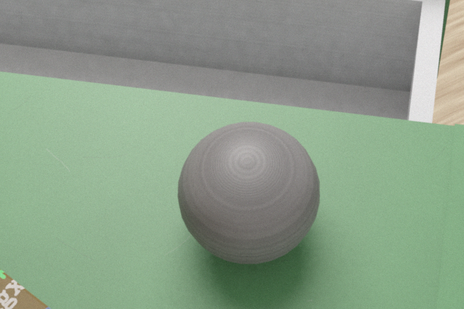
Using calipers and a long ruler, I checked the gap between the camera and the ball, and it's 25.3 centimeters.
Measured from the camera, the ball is 25.3 centimeters away.
